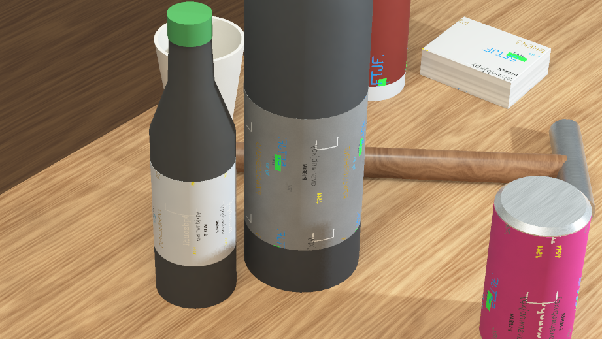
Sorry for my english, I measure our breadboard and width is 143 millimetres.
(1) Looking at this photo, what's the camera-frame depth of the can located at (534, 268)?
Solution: 1041 millimetres.
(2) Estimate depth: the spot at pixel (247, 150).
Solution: Roughly 1113 millimetres from the viewpoint.
